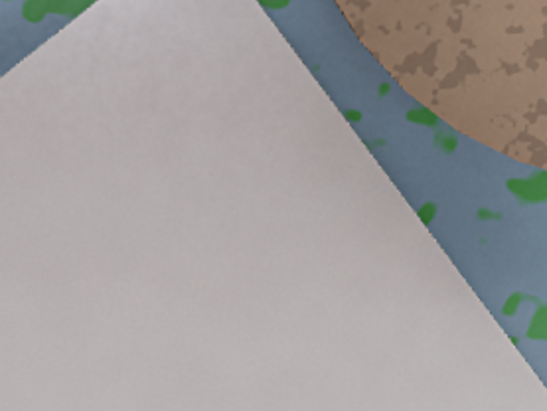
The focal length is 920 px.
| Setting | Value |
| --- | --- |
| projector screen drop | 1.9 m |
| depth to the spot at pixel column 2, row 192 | 0.12 m |
